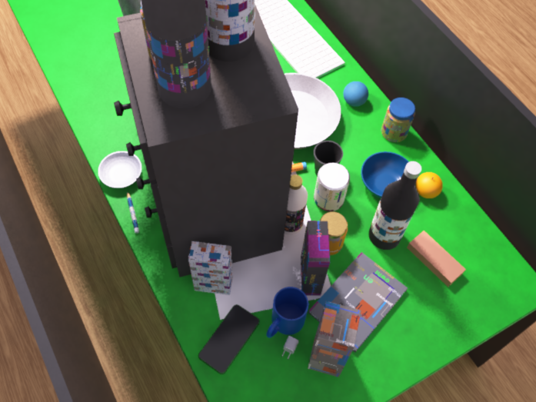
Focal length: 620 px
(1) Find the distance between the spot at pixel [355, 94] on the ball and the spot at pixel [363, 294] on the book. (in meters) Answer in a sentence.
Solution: The vector from the spot at pixel [355, 94] on the ball to the spot at pixel [363, 294] on the book has a length of 0.533 m.
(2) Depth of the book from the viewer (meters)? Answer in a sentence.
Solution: The distance from the camera to the book is 1.381 m.
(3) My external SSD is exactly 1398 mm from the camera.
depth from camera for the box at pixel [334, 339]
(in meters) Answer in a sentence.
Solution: Along the camera's viewing axis, the box at pixel [334, 339] is 1.122 m out.
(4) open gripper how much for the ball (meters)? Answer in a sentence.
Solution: The width of the ball is 0.064 m.
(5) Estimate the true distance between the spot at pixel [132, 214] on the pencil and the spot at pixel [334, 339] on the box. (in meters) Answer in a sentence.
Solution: The direct distance between the spot at pixel [132, 214] on the pencil and the spot at pixel [334, 339] on the box works out to 0.602 m.
